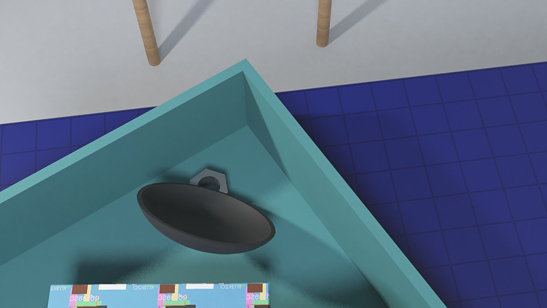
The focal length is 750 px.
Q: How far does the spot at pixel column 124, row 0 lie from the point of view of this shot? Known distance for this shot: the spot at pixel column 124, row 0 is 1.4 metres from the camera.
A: 1.4 metres
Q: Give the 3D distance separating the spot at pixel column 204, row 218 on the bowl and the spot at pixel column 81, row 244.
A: 0.07 metres
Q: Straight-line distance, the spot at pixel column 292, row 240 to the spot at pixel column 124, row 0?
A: 1.07 metres
